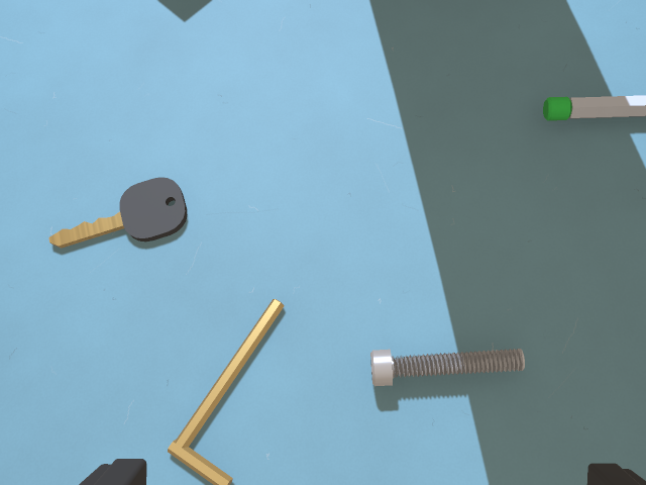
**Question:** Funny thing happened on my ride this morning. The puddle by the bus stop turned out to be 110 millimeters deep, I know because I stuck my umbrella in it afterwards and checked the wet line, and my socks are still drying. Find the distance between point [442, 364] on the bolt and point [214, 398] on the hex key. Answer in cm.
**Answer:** 8

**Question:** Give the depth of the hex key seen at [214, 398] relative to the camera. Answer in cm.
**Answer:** 21.1

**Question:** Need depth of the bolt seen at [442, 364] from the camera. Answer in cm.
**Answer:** 20.5

